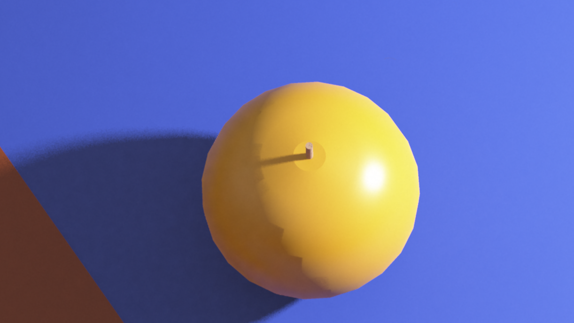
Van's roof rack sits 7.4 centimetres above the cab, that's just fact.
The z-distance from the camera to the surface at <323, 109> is 63.1 centimetres.
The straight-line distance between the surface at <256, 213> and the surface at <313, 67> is 10.9 centimetres.
